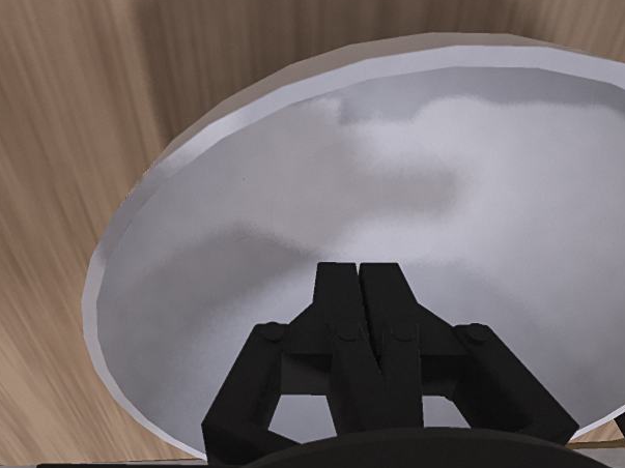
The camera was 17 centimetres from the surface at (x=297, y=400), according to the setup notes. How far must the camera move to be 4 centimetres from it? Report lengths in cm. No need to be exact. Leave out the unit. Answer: 13
